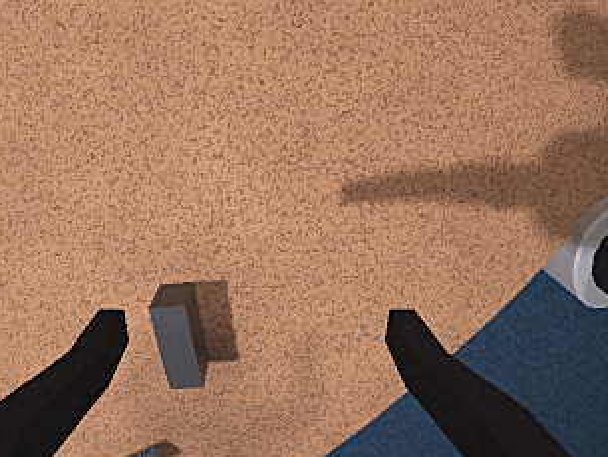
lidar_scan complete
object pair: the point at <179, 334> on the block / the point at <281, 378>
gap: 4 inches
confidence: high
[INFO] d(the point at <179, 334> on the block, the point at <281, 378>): 4 inches
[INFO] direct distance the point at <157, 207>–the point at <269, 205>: 3 inches
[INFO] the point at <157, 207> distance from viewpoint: 12 inches
